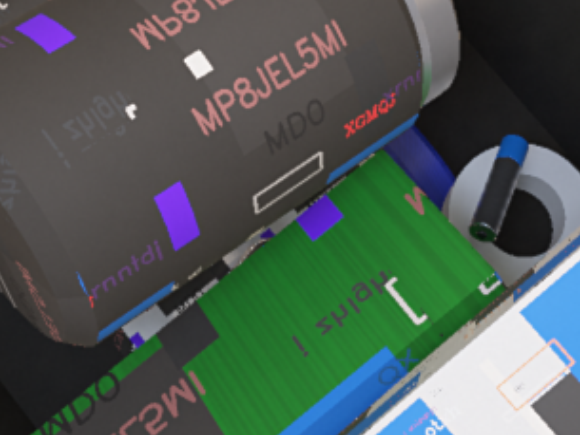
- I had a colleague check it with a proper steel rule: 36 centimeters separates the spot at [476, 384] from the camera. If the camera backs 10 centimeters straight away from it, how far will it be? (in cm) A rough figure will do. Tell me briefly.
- That comes to 46 centimeters.
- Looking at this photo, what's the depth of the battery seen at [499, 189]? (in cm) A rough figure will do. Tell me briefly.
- The depth is 50 centimeters.
